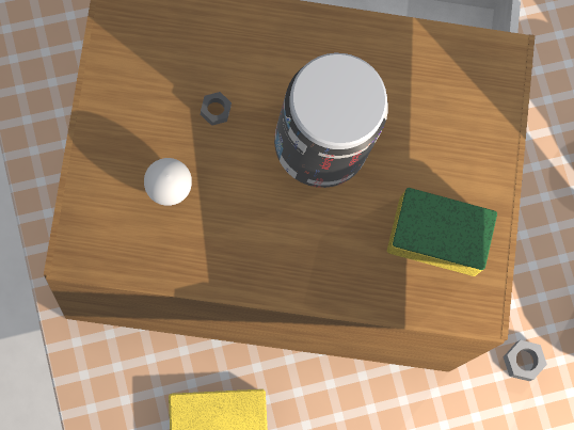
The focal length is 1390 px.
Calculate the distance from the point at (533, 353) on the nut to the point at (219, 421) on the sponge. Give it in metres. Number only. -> 0.35
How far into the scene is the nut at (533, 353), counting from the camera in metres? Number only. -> 1.51
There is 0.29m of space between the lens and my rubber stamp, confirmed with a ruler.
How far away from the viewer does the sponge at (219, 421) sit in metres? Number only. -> 1.45
